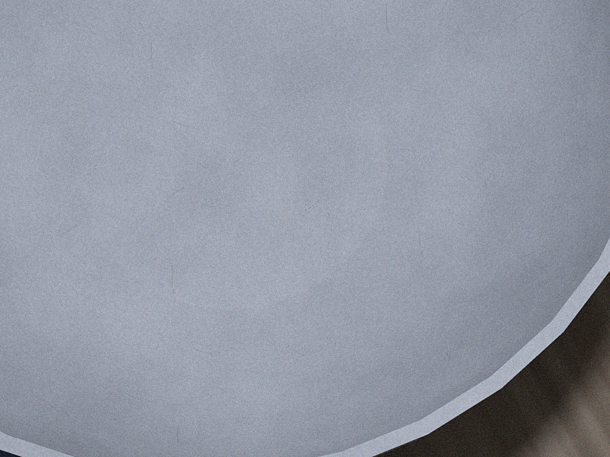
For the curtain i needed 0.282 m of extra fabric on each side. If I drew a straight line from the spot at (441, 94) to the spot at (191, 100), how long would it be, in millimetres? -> 63
